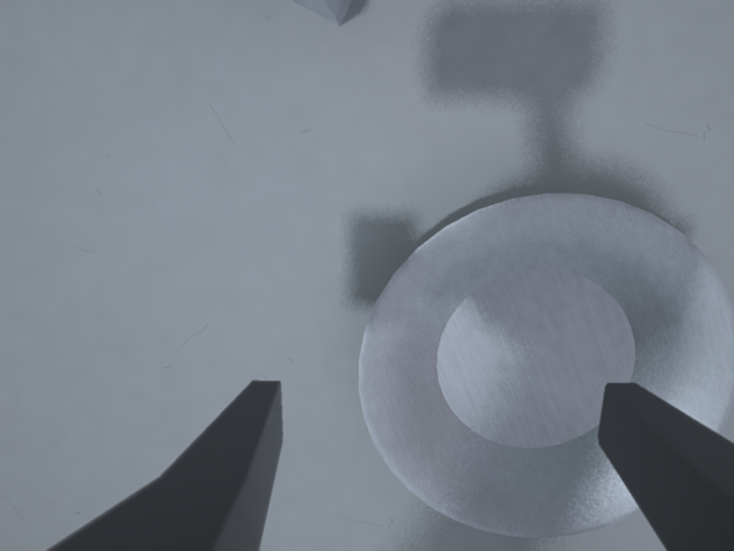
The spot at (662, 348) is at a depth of 22.3 centimetres.
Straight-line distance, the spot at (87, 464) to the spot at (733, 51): 32 centimetres.
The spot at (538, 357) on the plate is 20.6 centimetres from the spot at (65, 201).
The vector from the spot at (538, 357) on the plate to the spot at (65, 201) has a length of 20.6 centimetres.
